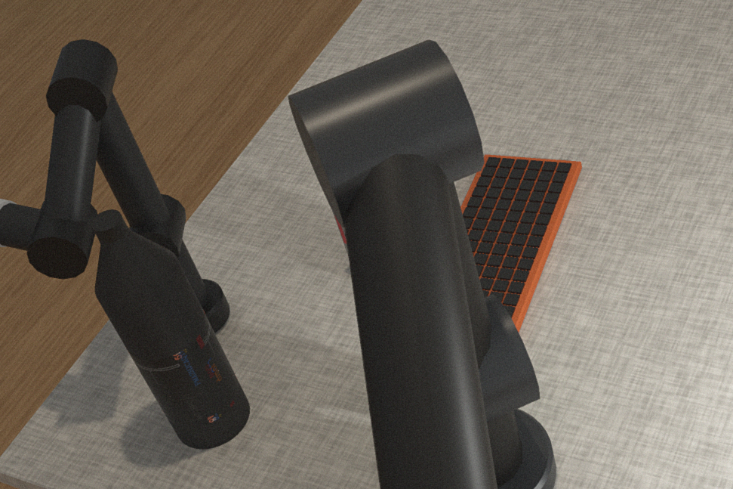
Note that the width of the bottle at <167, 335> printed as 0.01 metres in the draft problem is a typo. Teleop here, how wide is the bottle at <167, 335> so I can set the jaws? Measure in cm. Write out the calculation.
Distance ≈ 122.9 cm
Edge pixels: (125, 346), (201, 308)
Apparent size = √((201 - 125)² + (346 - 308)²) = 85 px
Focal length ≈ 1200 px
Real size = distance · apparent size / focal length = 122.9 · 85 / 1200 = 8.7 cm
